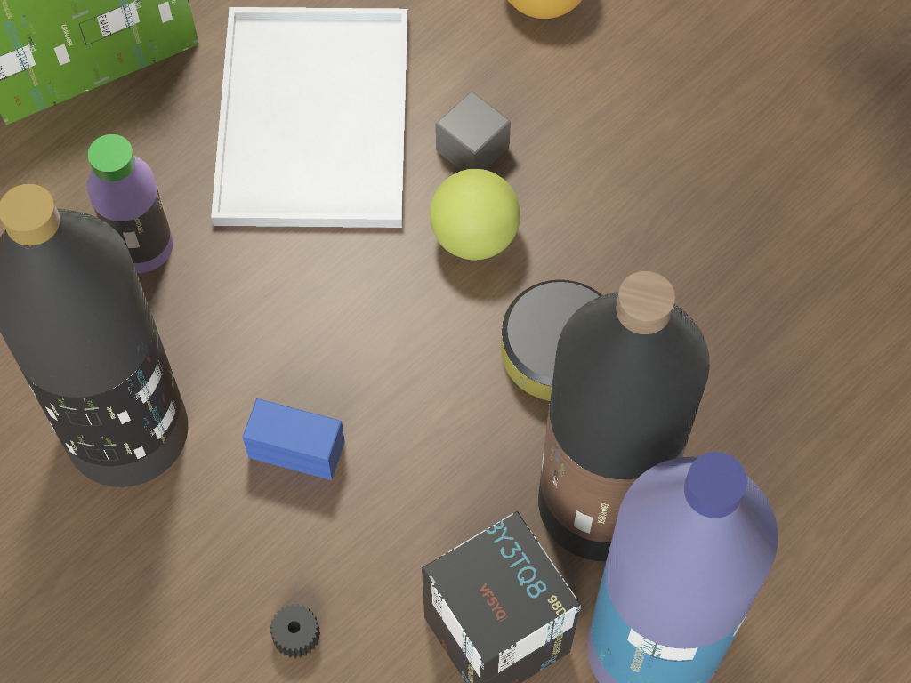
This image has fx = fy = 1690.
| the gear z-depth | 112.2 centimetres |
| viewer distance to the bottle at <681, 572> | 89 centimetres |
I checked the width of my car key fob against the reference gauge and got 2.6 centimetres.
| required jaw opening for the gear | 3.2 centimetres |
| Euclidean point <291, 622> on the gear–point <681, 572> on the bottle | 33.2 centimetres |
